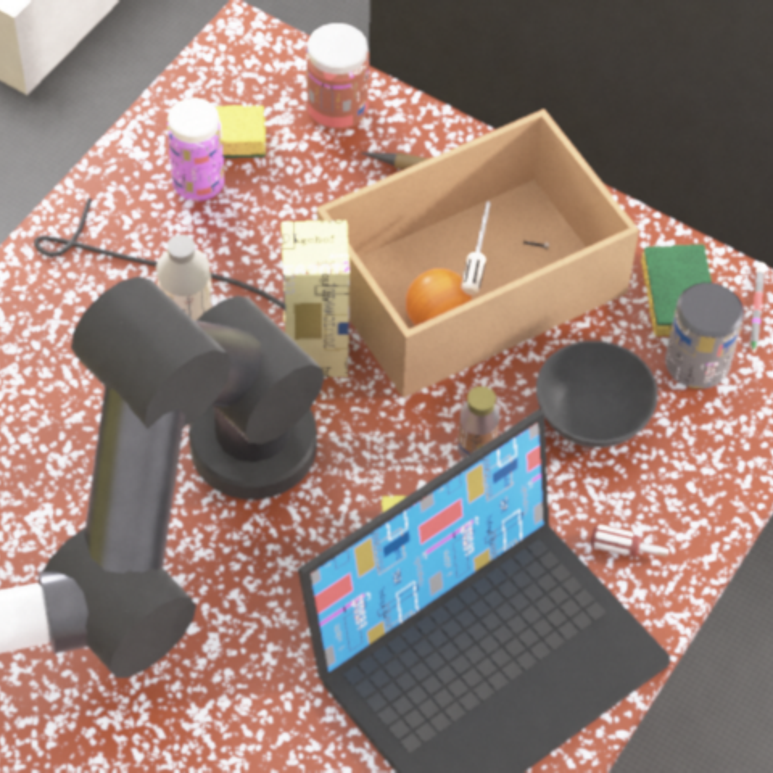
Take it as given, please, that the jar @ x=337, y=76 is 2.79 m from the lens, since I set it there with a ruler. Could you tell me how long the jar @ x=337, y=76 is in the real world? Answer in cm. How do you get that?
Depth ≈ 279.0 cm (as stated)
Edges: (337, 24), (337, 128)
Size in the image = 128 − 24 = 104 px
Focal length ≈ 2240 px
Actual size = depth × size in the image ÷ focal length = 279.0 × 104 ÷ 2240 = 13.0 cm
